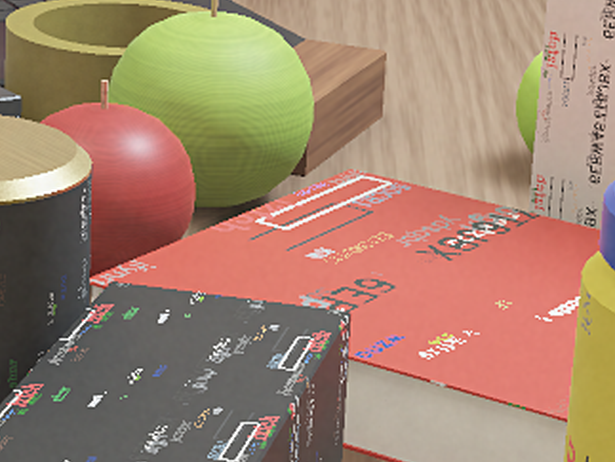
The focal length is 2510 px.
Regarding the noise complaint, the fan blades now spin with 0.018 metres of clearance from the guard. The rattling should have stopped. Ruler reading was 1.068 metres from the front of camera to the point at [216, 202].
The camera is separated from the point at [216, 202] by 1.068 metres.
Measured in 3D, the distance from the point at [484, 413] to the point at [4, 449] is 0.219 metres.
